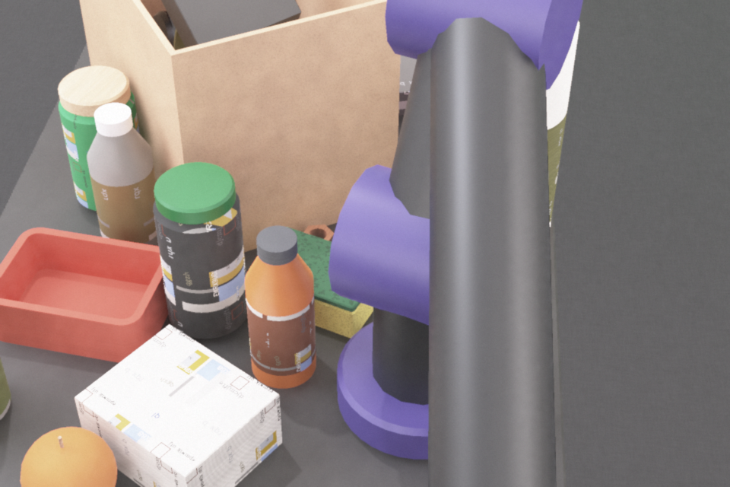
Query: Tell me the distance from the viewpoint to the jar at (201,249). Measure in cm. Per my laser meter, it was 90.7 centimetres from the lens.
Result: It's 90.7 centimetres, as stated.
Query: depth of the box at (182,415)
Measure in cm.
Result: That's 84.5 centimetres.
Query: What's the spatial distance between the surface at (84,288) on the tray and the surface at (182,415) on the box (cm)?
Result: I get 22.4 centimetres.
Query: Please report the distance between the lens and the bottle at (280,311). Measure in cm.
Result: 88.3 centimetres.
